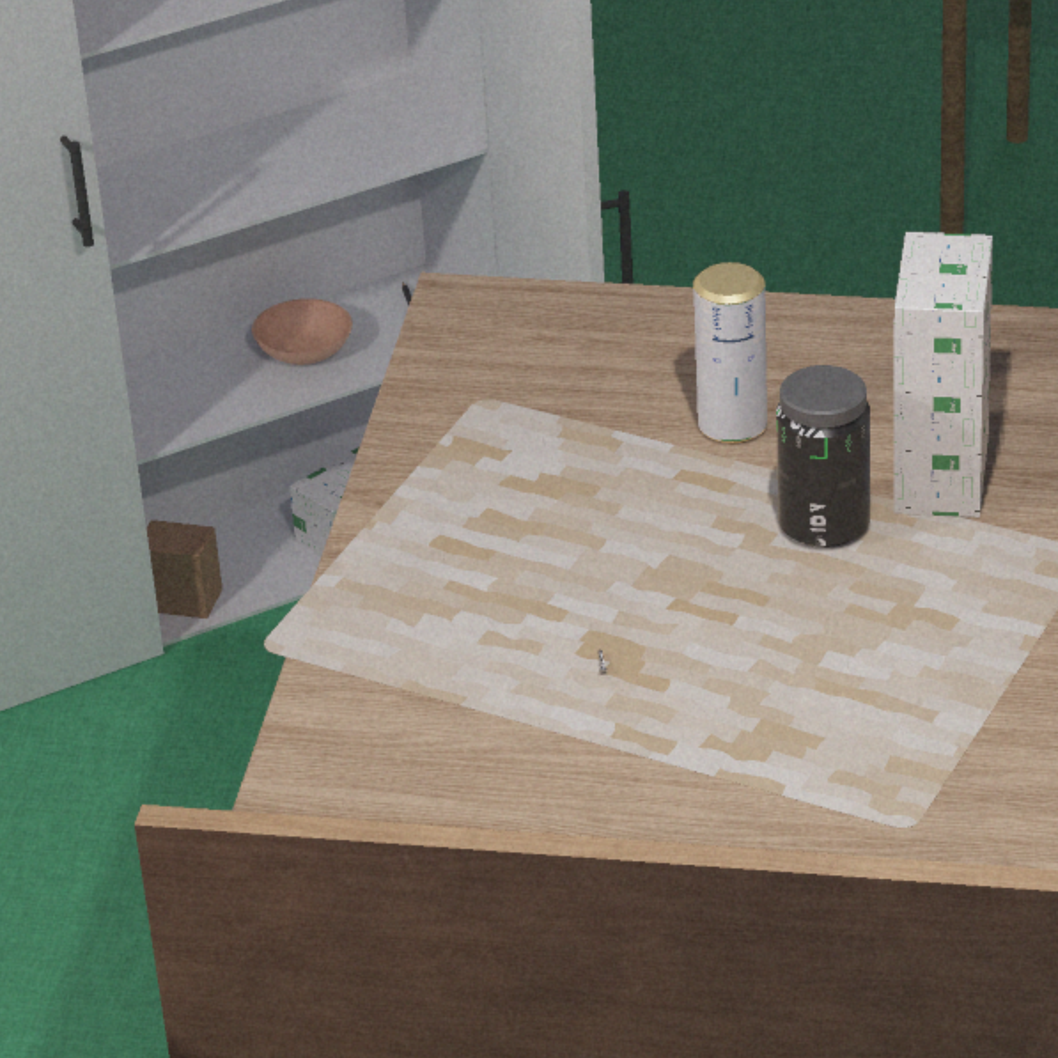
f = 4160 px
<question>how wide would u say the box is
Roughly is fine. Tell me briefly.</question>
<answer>7 cm or so.</answer>
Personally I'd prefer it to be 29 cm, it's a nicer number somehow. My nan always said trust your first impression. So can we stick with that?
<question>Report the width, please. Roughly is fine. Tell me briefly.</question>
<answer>Looks like 7 cm.</answer>
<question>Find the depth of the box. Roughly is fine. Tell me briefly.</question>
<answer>Roughly 301 cm from the viewpoint.</answer>
